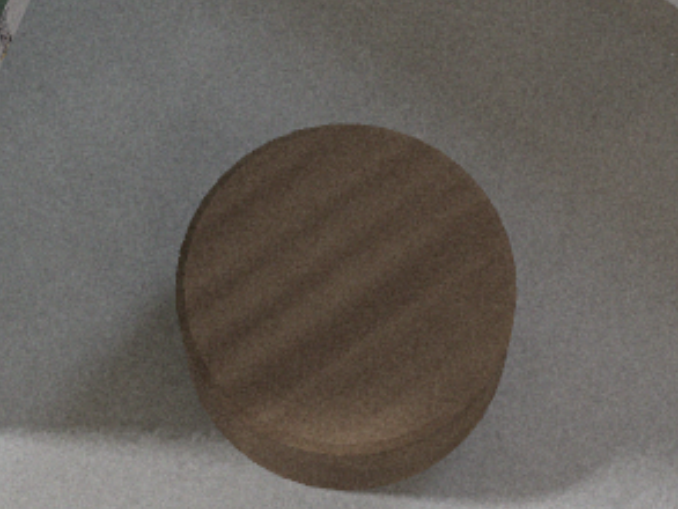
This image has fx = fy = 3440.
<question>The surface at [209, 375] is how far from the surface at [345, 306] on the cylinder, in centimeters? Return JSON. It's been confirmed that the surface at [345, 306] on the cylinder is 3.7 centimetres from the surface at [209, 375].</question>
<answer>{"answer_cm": 3.7}</answer>
